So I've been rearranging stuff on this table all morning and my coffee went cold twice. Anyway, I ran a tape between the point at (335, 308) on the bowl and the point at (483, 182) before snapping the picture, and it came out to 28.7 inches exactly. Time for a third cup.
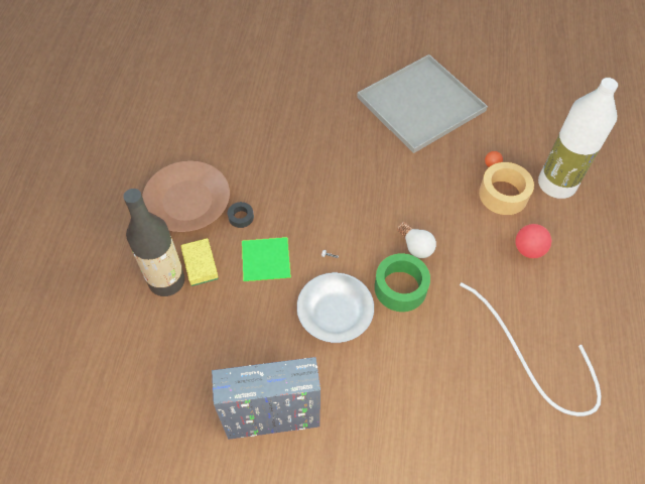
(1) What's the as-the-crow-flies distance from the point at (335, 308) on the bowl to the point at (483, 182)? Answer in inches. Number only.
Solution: 28.7
